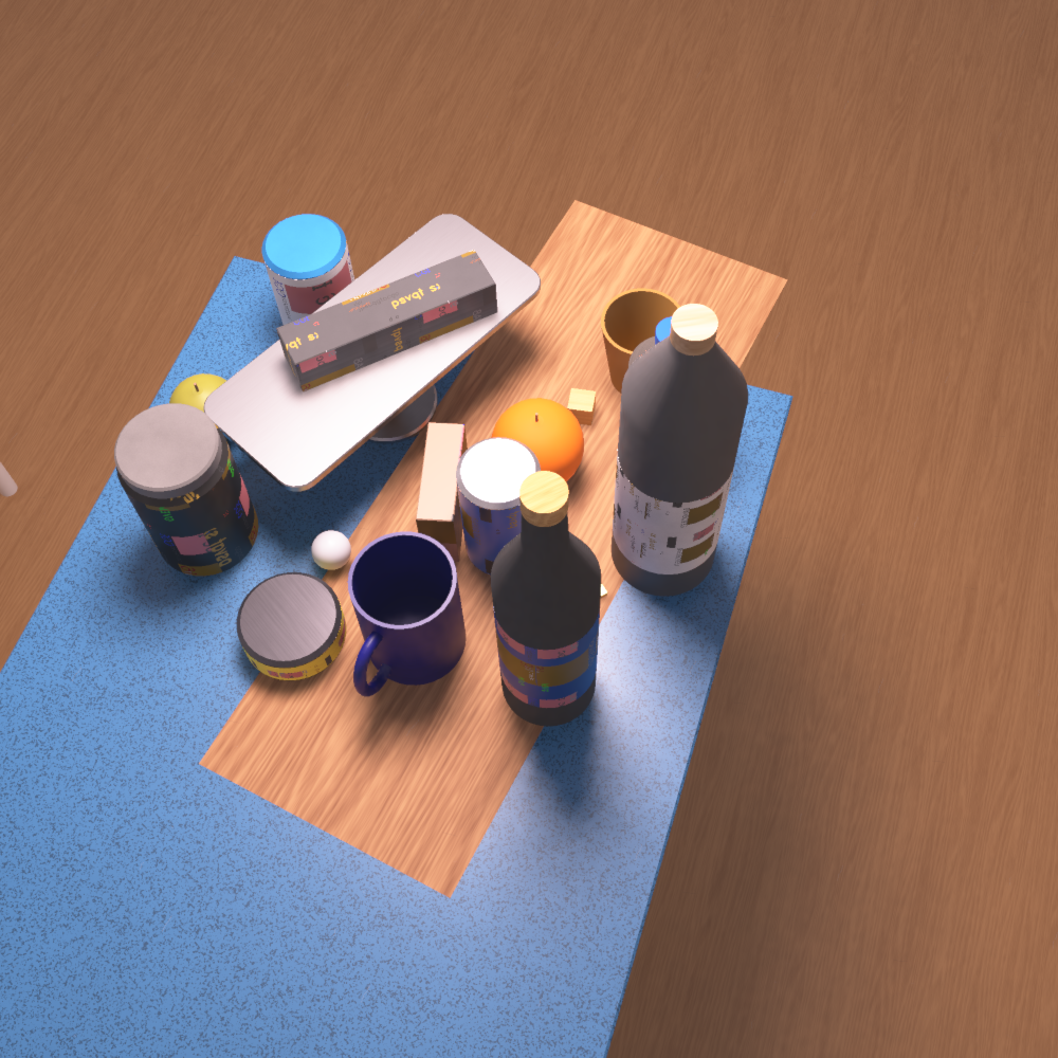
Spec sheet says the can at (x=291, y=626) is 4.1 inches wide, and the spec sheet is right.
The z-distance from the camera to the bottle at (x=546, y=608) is 42.9 inches.
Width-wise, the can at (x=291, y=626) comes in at 4.1 inches.
